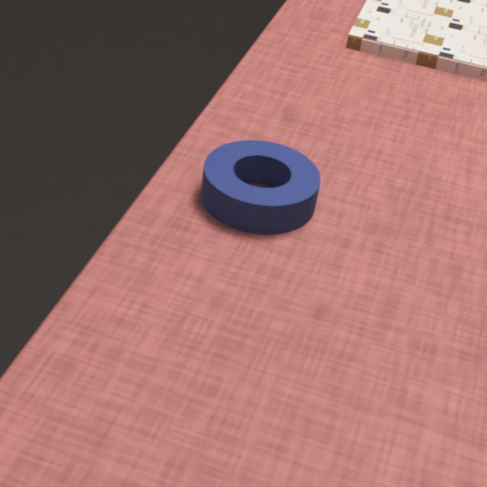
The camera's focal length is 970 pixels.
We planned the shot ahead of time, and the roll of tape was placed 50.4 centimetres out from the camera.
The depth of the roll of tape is 50.4 centimetres.
